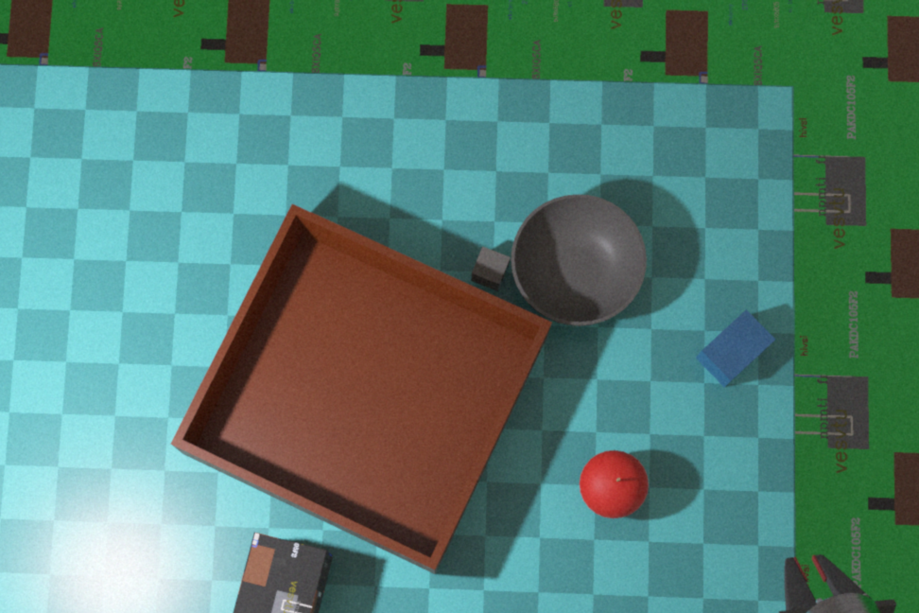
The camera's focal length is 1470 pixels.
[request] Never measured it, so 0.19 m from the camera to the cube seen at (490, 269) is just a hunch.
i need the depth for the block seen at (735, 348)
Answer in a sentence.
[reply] The block seen at (735, 348) sits about 1.35 m away.
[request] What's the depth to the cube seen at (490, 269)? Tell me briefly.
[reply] Looks like 1.37 m.
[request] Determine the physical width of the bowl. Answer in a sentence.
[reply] I'd say 0.12 m.
